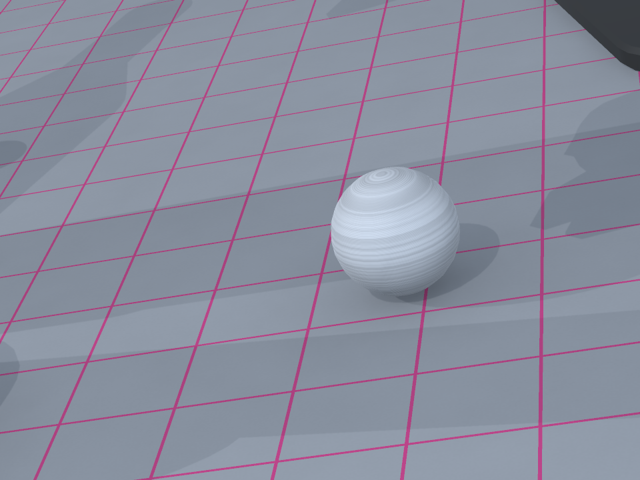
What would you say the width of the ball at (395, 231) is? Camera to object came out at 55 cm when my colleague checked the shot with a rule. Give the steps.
Distance from the camera ≈ 55.0 cm (given)
Opposite edges: (331, 231), (459, 231)
Size in pixels = 459 − 331 = 128 px
Focal length ≈ 1800 px
True size = distance from the camera × size in pixels / focal length = 55.0 × 128 / 1800 = 3.9 cm
